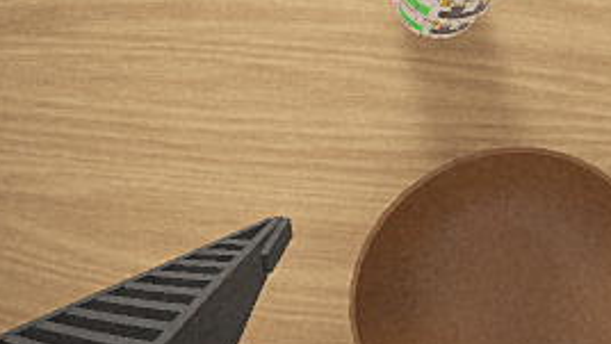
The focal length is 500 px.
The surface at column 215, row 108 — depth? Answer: Approximately 311 millimetres
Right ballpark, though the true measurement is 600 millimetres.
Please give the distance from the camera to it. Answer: 600 millimetres
